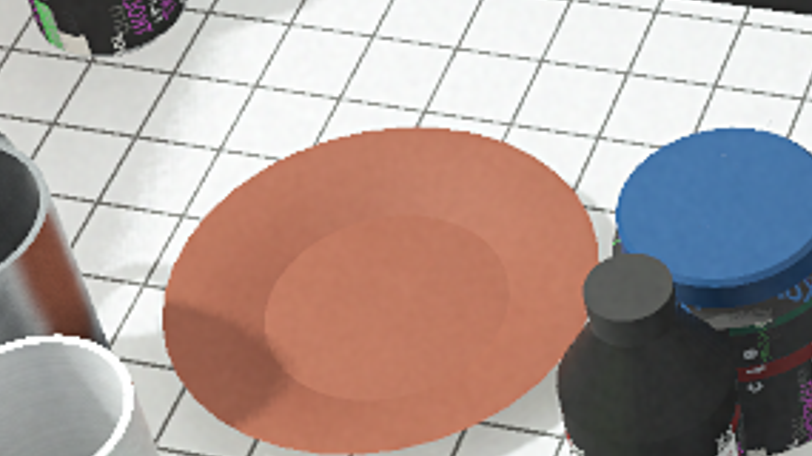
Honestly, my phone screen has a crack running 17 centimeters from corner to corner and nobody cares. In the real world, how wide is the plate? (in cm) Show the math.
Depth ≈ 121.4 cm
Edges: (165, 344), (594, 237)
Span in pixels = √((594 - 165)² + (344 - 237)²) = 442 px
Focal length ≈ 3130 px
Physical span = depth · span in pixels / focal length = 121.4 · 442 / 3130 = 17.1 cm
